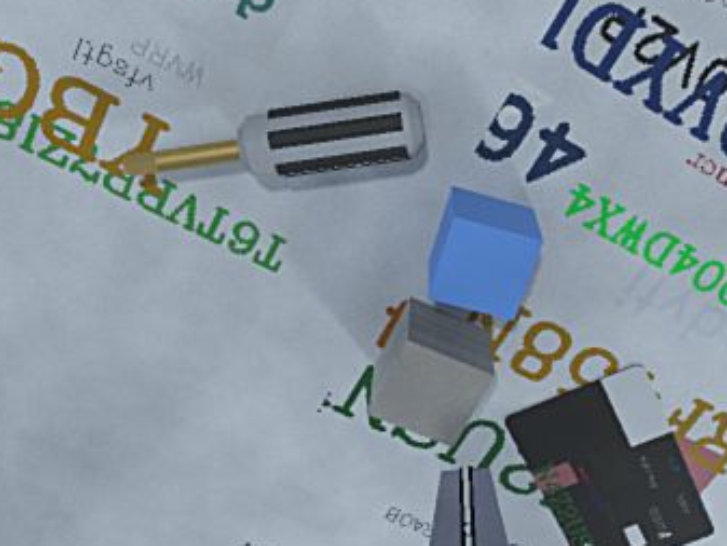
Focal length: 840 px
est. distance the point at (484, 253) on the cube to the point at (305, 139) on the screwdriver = 6.1 cm
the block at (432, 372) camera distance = 26 cm
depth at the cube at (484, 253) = 24.5 cm
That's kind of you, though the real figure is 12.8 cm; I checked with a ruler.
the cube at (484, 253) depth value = 12.8 cm
